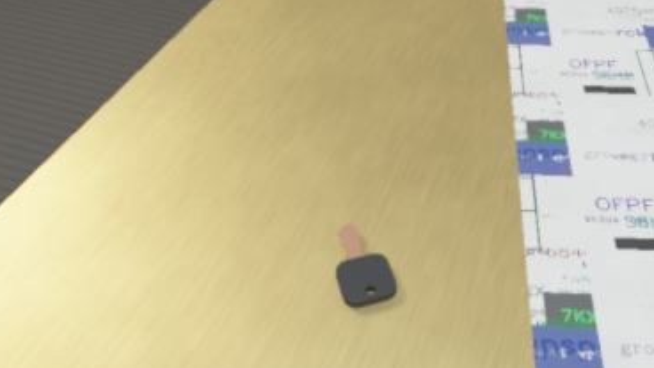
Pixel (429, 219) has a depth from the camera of 0.315 meters.
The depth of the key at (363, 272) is 0.293 meters.
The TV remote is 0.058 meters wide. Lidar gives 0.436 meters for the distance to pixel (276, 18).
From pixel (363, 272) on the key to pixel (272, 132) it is 0.101 meters.
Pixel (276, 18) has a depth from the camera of 0.436 meters.
